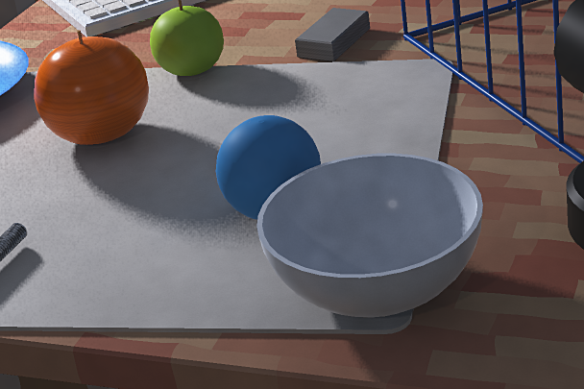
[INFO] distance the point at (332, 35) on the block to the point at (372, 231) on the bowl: 29 centimeters
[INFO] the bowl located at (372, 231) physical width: 12.2 centimeters
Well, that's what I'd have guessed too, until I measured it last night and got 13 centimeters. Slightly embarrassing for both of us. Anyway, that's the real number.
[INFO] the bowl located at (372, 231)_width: 13 centimeters
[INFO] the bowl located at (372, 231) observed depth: 76.4 centimeters
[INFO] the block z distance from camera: 104.3 centimeters
